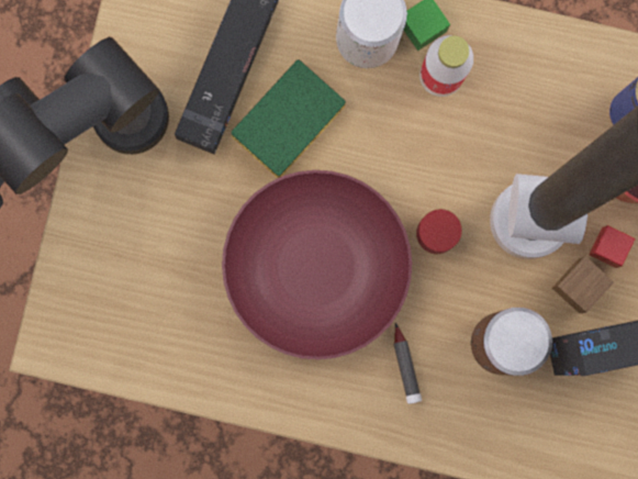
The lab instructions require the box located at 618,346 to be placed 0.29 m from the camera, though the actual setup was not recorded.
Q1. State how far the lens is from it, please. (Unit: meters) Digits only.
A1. 1.48

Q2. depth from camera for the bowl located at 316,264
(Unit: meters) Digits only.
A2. 1.65

